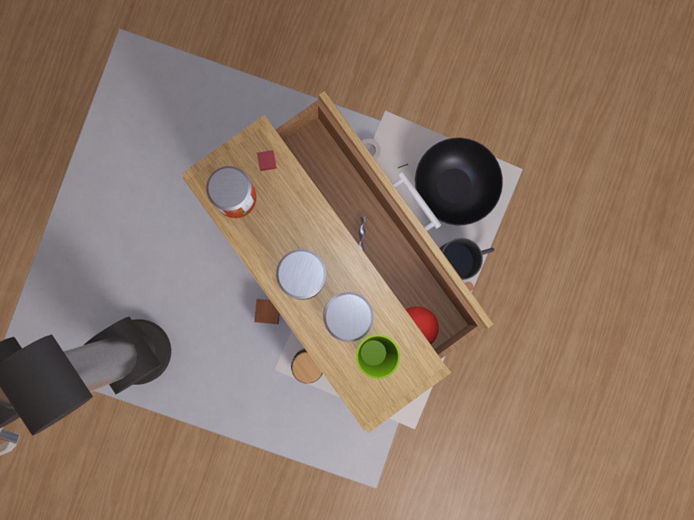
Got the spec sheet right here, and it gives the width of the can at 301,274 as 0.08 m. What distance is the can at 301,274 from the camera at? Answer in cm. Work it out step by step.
True span ≈ 8.0 cm (from the question)
Edges: (276, 274), (325, 274)
Span in the image = 325 − 276 = 49 px
Focal length ≈ 920 px
Distance = focal length × true span / span in the image = 920 × 8.0 / 49 = 150.2 cm
